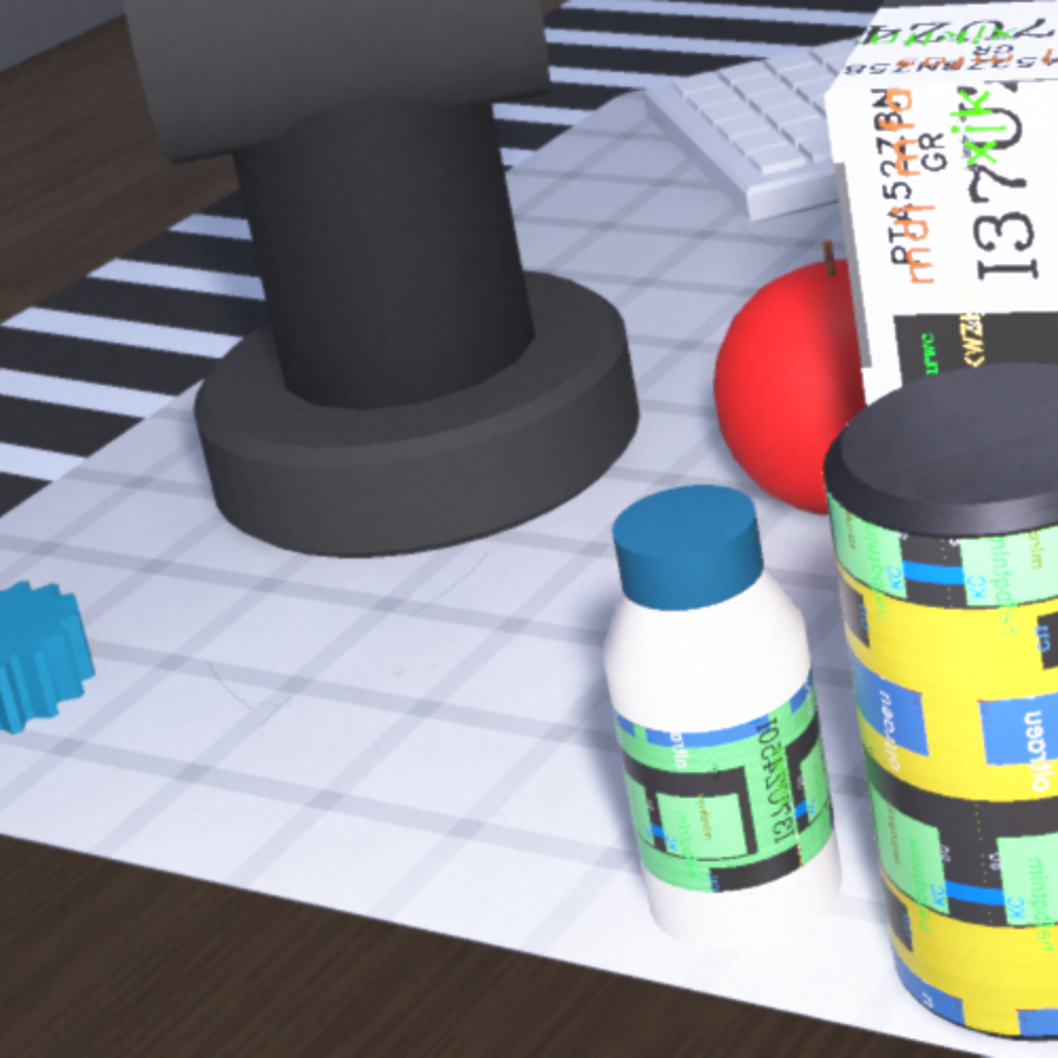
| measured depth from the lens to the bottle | 55.8 centimetres |
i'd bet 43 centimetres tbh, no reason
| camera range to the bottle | 55.8 centimetres |
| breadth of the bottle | 4.2 centimetres |
